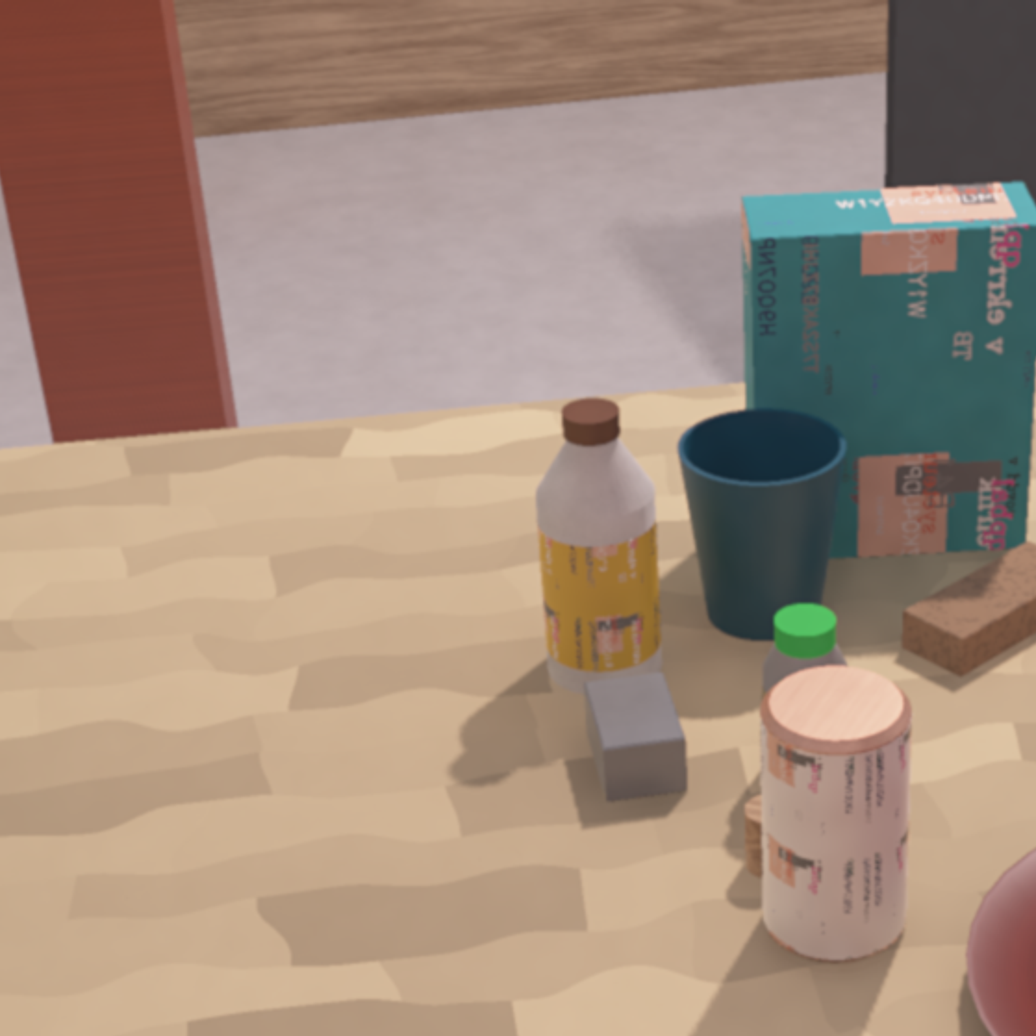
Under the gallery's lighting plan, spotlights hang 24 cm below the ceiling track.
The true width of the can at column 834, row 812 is 6.4 cm.
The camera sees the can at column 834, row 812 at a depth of 96.7 cm.
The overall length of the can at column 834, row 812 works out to 13.2 cm.
